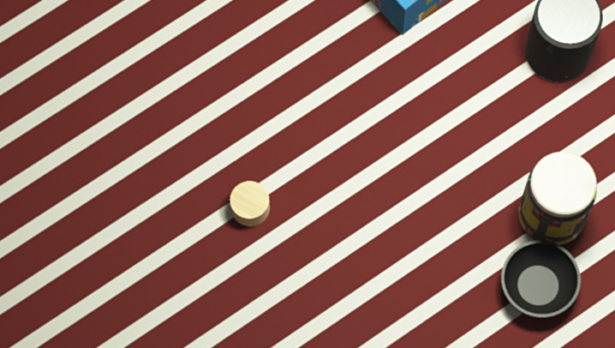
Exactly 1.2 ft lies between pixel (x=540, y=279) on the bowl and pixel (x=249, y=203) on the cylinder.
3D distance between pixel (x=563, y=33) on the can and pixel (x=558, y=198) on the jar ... 0.7 ft
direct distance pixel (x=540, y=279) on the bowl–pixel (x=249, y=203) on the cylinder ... 1.2 ft
